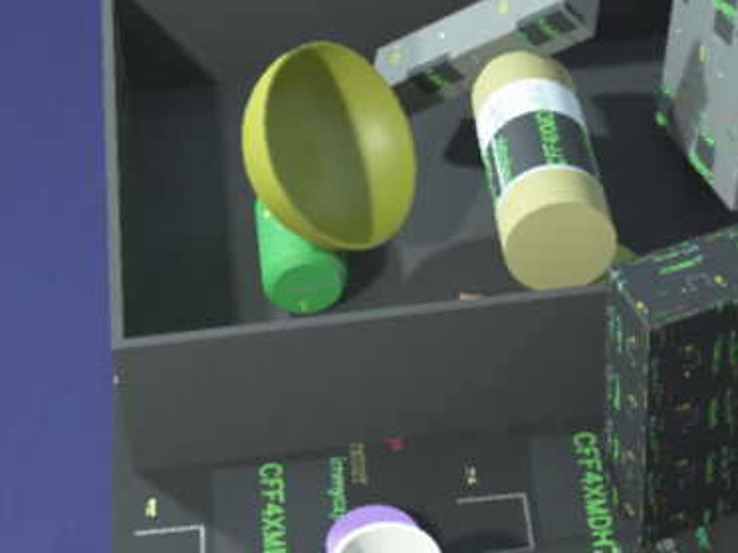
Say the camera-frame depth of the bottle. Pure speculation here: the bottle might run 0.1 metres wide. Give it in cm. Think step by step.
Real size ≈ 7.5 cm
Edges: (488, 182), (594, 158)
Size in the image = √((594 − 488)² + (182 − 158)²) = 109 px
Focal length ≈ 2330 px
Depth = focal length × real size / size in the image = 2330 × 7.5 / 109 = 160.3 cm
